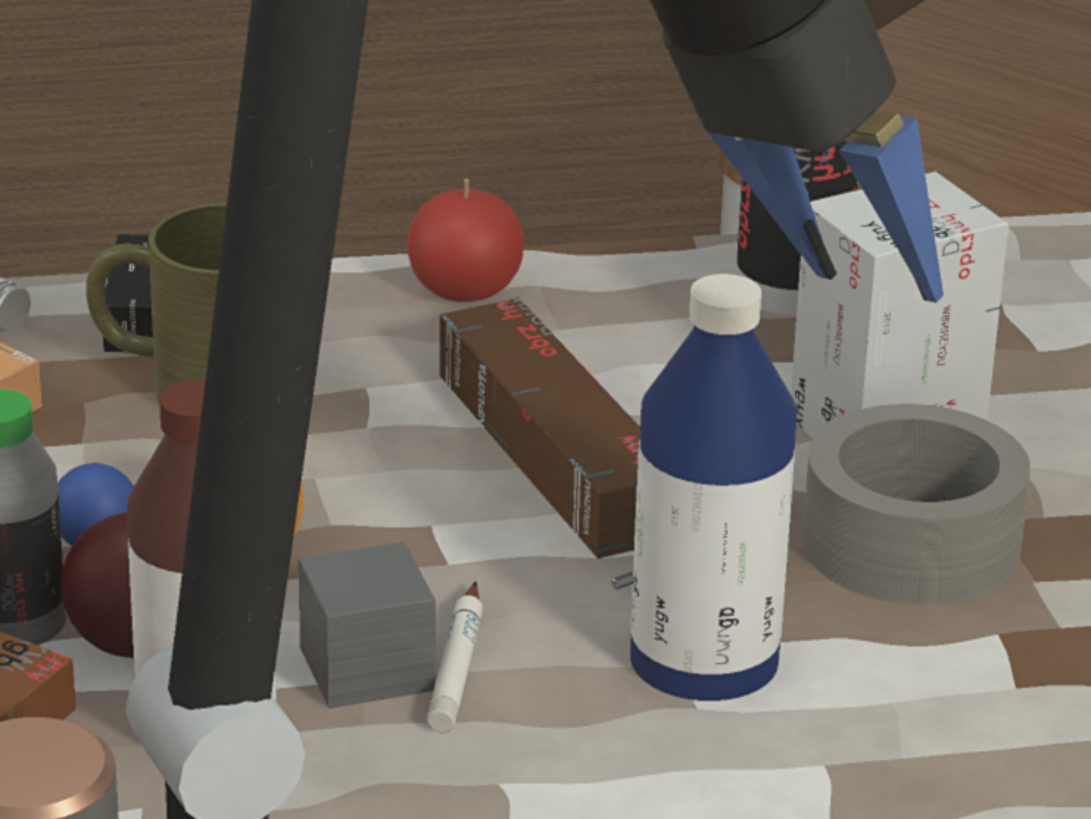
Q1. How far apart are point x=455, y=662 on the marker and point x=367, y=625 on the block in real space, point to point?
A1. 0.05m

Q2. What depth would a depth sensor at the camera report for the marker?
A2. 1.56m

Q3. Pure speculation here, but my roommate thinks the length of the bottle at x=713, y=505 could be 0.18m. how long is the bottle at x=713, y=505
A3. 0.2m

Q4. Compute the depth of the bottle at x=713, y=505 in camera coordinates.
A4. 1.5m

